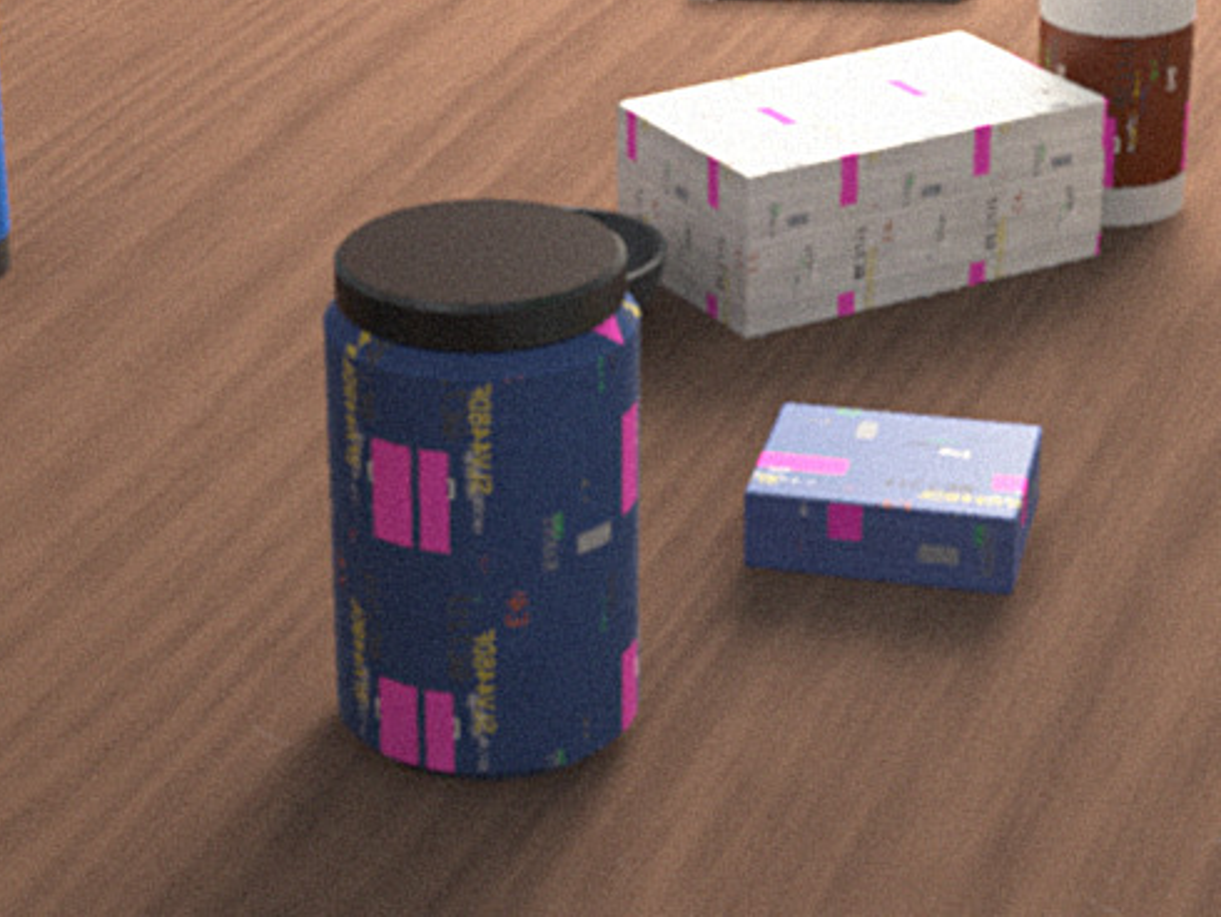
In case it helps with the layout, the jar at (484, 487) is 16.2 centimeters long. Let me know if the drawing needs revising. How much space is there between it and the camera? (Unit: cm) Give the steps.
Actual size ≈ 16.2 cm (from the question)
Opposite edges: (482, 200), (482, 778)
Size in pixels = 778 - 200 = 578 px
Focal length ≈ 3540 px
Distance from the camera = focal length · actual size / size in pixels = 3540 · 16.2 / 578 = 99.2 cm
